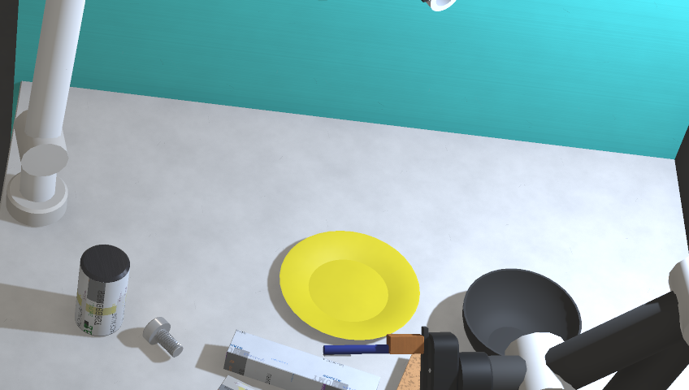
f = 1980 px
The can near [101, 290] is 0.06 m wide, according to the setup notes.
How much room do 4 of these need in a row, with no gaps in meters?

0.24 m

